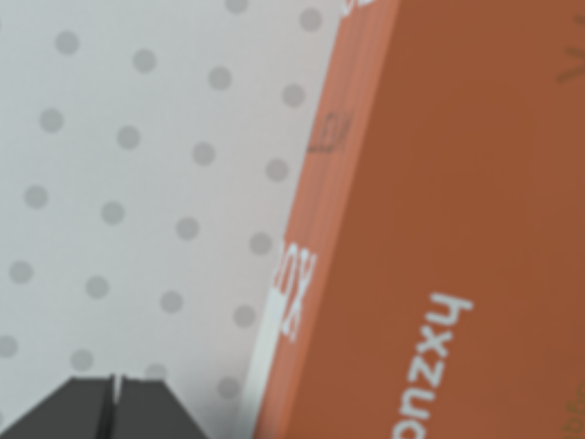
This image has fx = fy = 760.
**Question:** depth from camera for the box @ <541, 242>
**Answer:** Depth: 3.9 in.

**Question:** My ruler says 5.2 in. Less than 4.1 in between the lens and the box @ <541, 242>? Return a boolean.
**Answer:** False

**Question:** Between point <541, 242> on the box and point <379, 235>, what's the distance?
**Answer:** Straight line: 1.1 in.

